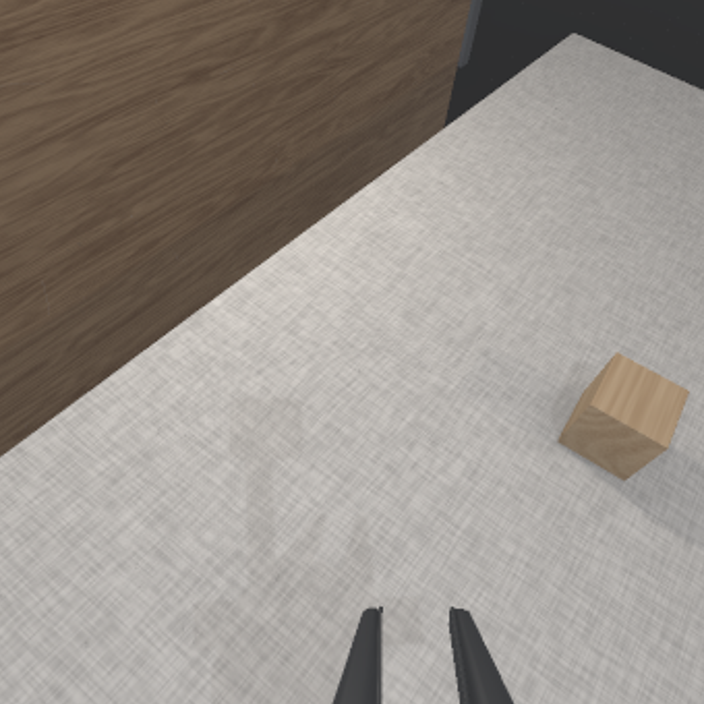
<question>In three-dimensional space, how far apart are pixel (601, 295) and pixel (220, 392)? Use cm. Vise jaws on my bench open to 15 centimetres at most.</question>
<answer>36 centimetres</answer>
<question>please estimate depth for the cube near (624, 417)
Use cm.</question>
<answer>32 centimetres</answer>
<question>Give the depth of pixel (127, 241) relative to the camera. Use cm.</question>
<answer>58 centimetres</answer>
